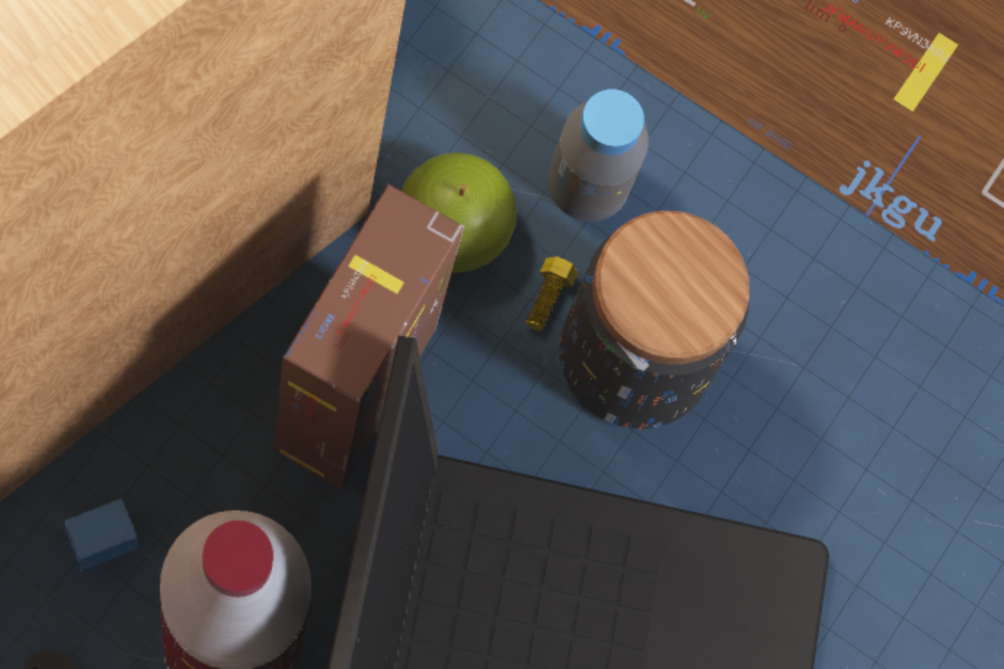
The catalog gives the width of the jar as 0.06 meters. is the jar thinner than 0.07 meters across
Yes.
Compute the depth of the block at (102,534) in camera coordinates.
1.07 meters.
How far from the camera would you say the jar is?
1.03 meters.
